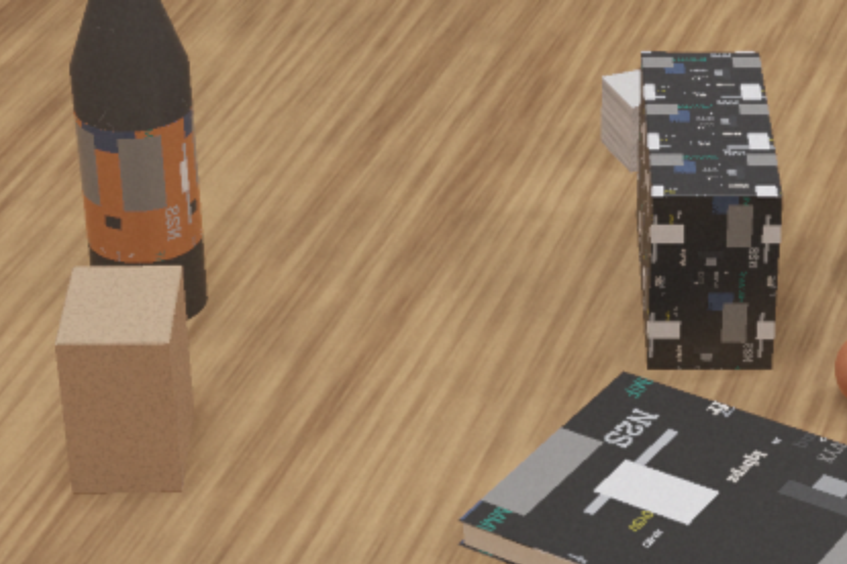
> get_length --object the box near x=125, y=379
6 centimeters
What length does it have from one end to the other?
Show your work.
Real size ≈ 6.0 cm (your figure)
No estimate is needed, so the answer is 6.0 cm.
